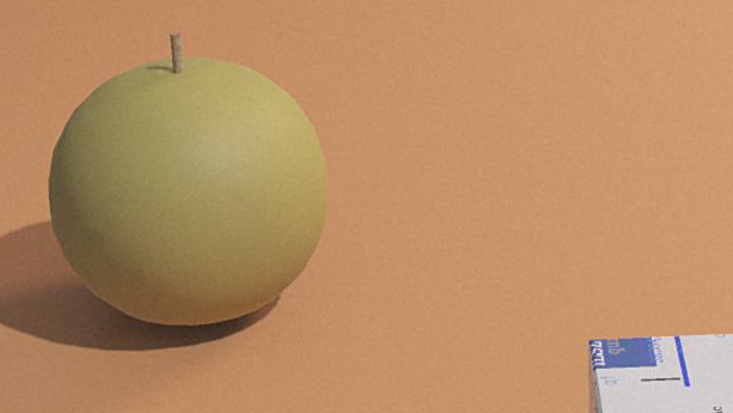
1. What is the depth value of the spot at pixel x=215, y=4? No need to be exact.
About 0.84 meters.
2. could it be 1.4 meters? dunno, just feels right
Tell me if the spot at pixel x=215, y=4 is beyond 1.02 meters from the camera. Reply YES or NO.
NO.
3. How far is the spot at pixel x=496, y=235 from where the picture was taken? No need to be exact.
About 0.67 meters.
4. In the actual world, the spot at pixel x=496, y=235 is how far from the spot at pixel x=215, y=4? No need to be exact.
About 0.21 meters.
